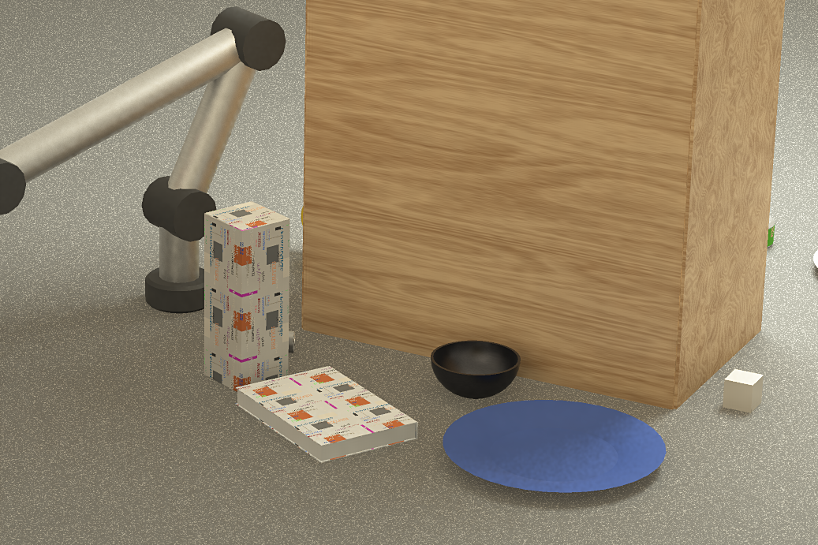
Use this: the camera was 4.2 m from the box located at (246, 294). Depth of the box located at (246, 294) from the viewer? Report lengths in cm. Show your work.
Distance = 420.0 cm (as stated)
Answer: 420.0 cm
